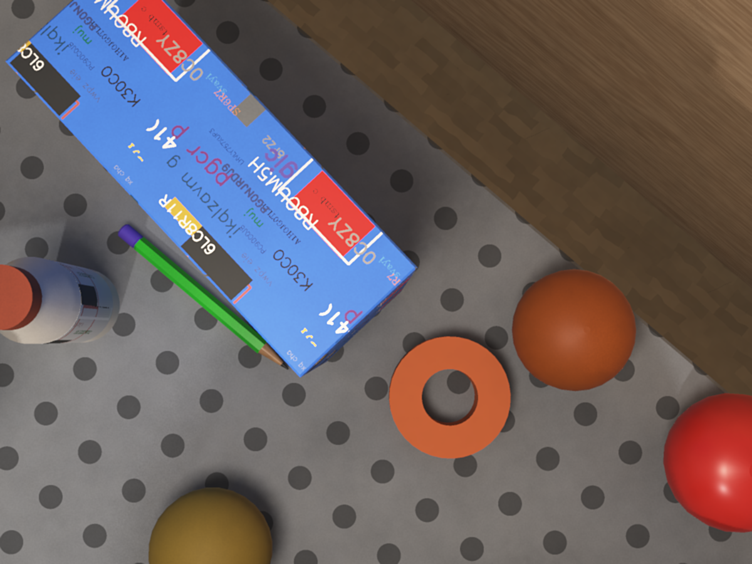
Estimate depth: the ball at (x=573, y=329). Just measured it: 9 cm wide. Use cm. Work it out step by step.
True size = 9.0 cm (from the question)
Opposite edges: (530, 286), (616, 373)
Size in pixels = √((616 - 530)² + (373 - 286)²) = 122 px
Focal length ≈ 960 px
Distance from the camera = focal length × true size / size in pixels = 960 × 9.0 / 122 = 70.8 cm
